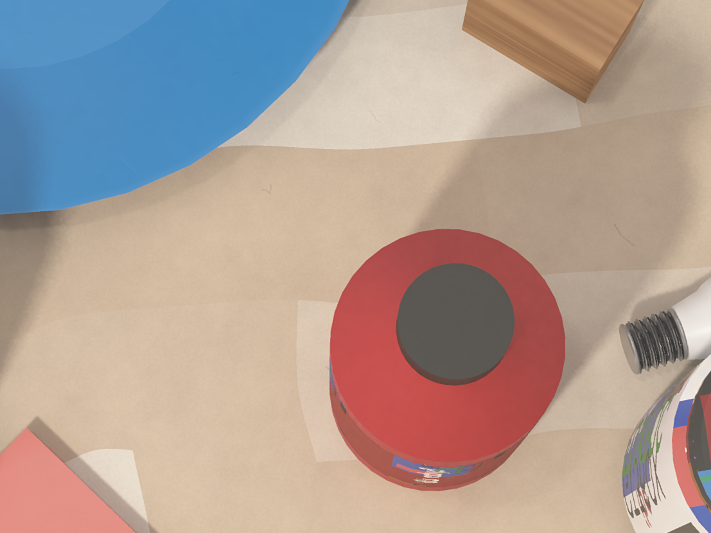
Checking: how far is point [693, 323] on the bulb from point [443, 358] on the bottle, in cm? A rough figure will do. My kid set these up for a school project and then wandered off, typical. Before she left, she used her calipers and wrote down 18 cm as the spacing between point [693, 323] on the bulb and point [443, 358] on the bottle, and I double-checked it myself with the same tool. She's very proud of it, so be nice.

It's 18 cm.

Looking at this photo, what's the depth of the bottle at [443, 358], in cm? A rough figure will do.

It's 76 cm away.

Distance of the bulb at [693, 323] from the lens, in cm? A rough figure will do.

Depth: 91 cm.

